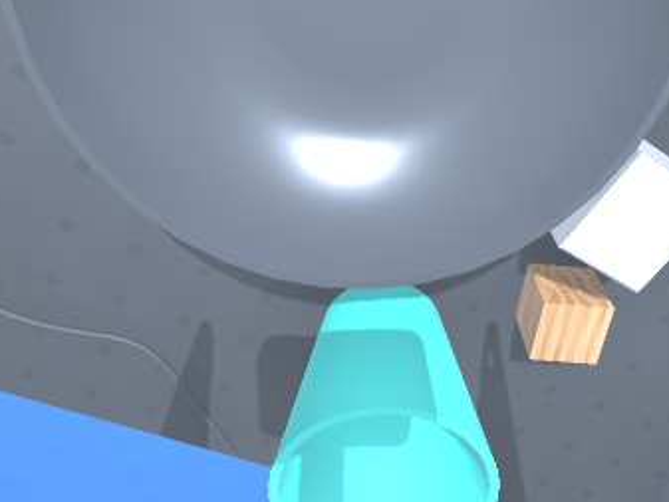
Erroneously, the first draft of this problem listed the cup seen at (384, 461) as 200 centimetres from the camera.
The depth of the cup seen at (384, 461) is 25.8 centimetres.
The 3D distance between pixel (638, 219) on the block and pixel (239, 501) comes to 175.5 centimetres.
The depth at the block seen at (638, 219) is 19.4 centimetres.
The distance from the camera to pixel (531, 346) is 24.9 centimetres.
